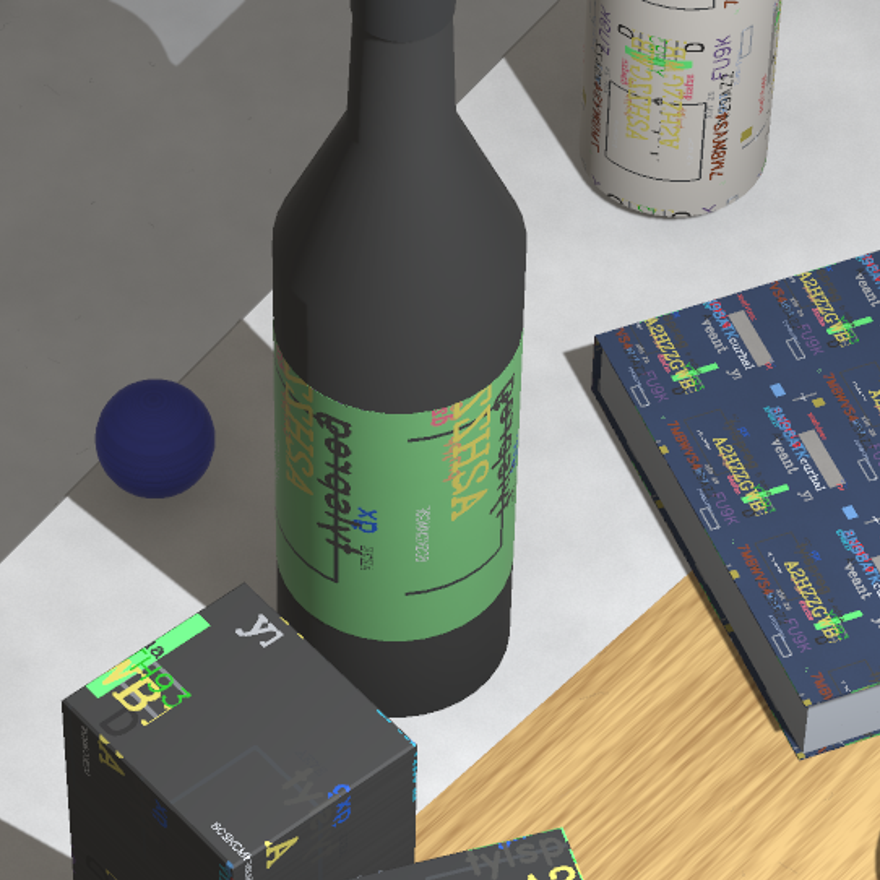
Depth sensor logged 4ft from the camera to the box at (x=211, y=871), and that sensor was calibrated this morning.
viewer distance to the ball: 5ft
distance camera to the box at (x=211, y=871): 4ft
